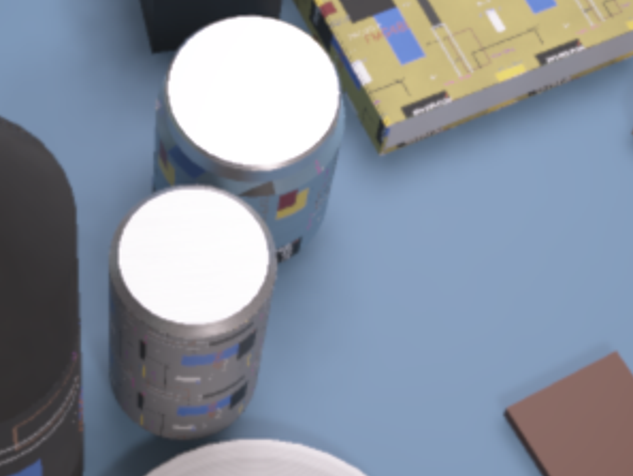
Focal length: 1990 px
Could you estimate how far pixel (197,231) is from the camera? 78 centimeters
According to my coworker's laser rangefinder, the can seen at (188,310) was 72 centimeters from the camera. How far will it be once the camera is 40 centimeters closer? 32 centimeters
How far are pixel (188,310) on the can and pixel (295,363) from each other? 12.8 centimeters
